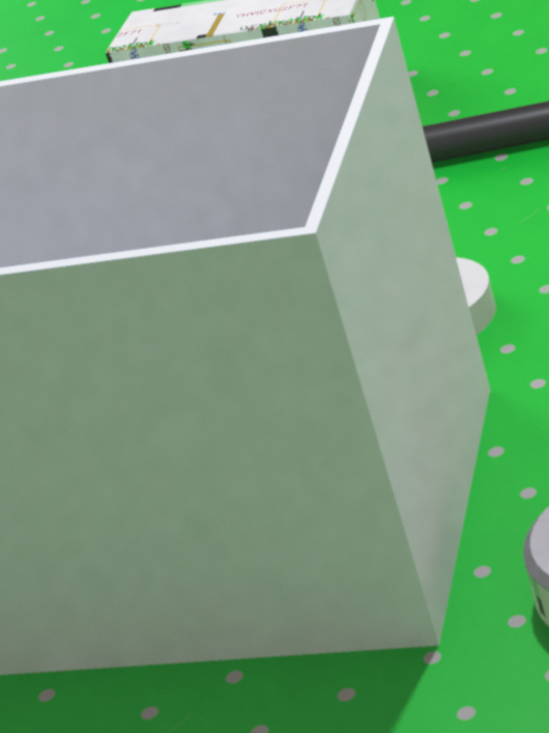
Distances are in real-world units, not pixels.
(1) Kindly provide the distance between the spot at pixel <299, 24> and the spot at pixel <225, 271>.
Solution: 0.591 m
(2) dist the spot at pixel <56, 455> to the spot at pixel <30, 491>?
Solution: 0.027 m
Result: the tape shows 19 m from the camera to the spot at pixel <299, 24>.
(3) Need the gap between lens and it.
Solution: Roughly 1.366 m. The 19 m figure must have the wrong number or unit.
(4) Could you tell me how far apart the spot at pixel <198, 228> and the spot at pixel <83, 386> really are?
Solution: 0.198 m
